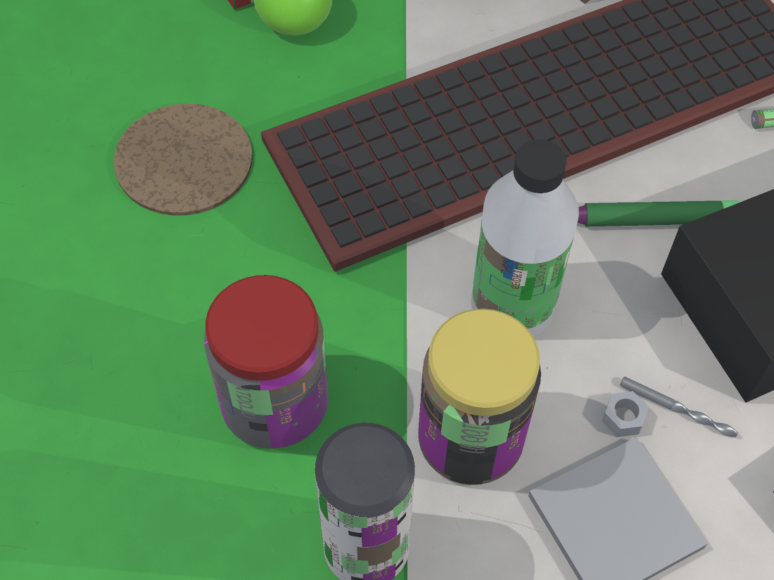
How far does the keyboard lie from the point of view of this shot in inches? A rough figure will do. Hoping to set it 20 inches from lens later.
The depth of the keyboard is 36 inches.

